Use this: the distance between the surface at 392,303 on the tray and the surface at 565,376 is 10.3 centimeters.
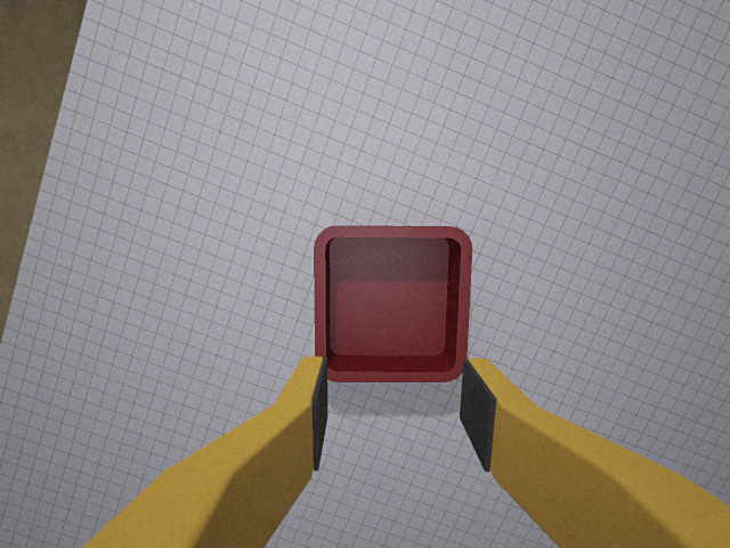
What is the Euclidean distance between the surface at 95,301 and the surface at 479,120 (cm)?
Approximately 21.6 centimeters

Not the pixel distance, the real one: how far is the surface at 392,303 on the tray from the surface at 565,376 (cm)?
10.3 centimeters

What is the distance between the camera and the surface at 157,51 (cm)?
Approximately 15.2 centimeters

